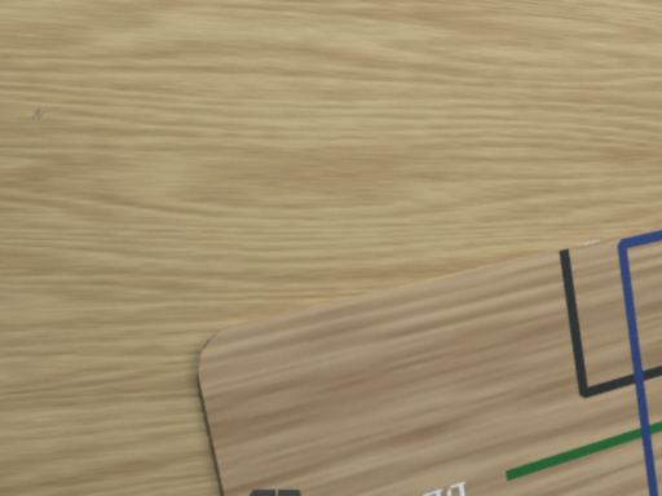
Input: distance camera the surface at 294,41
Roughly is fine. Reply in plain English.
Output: 16 cm, roughly.
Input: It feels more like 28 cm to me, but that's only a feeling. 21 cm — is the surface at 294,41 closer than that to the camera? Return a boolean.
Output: true
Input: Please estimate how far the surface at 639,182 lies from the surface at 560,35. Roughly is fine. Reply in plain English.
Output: About 6 cm apart.
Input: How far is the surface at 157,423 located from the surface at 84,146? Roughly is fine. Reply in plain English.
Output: Looks like 8 cm.
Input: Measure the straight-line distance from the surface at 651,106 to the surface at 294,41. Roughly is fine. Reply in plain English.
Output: Roughly 12 cm in a straight line.
